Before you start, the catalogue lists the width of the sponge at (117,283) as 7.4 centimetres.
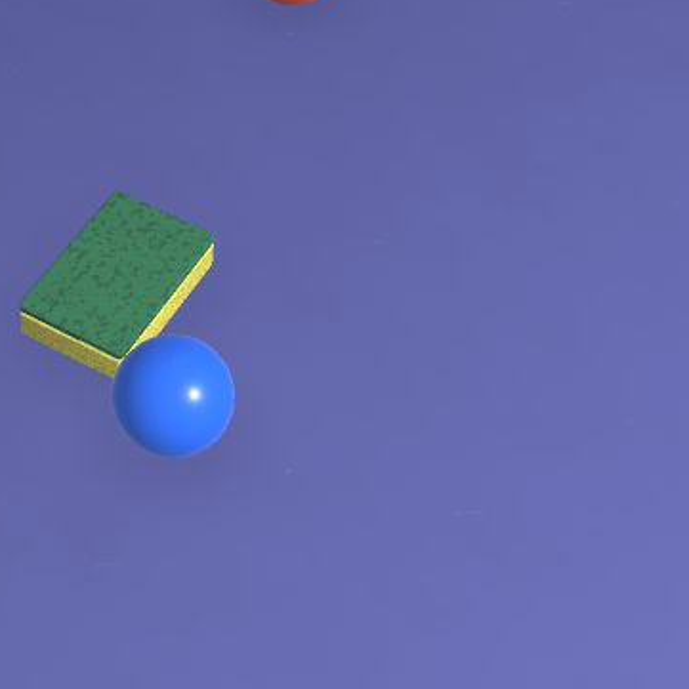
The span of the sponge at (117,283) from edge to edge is 7.4 centimetres.
